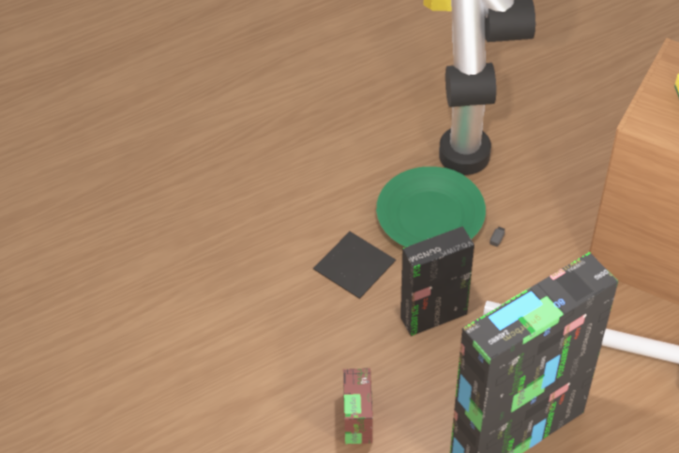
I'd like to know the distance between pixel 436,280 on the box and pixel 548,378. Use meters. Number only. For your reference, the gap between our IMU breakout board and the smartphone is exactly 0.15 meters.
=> 0.24
